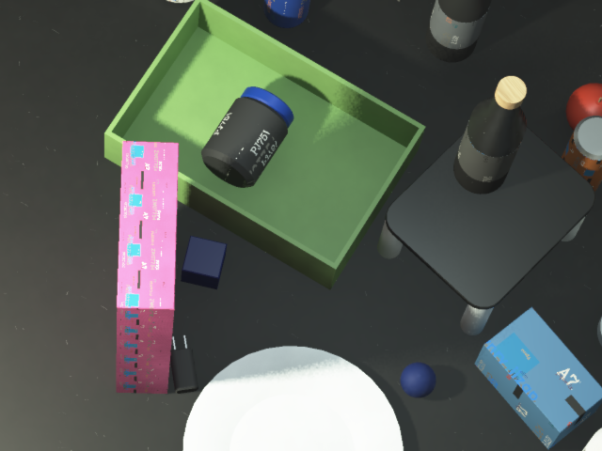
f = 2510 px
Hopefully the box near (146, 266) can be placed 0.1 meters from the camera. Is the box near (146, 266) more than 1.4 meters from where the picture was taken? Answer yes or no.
yes
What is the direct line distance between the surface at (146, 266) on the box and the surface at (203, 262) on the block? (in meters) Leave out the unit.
0.3
